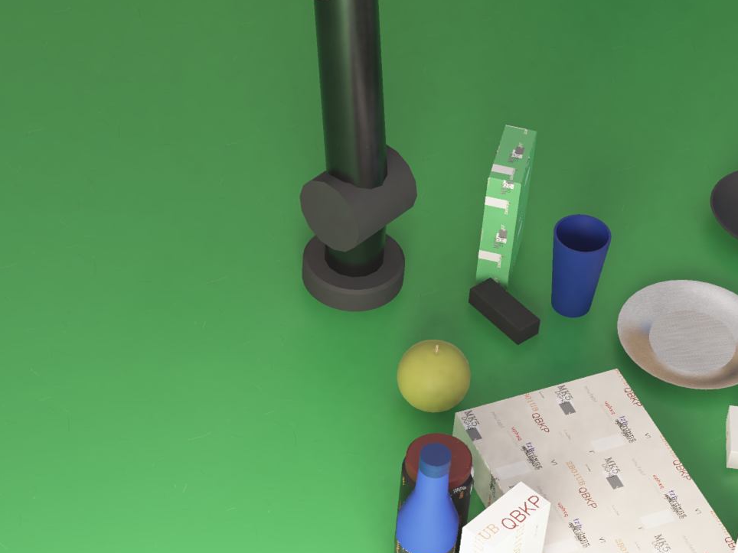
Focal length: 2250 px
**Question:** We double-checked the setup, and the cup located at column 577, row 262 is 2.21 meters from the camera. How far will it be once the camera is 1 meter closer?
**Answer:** That would be 1.21 meters.

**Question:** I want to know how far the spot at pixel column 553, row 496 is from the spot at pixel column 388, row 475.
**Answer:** 0.17 meters

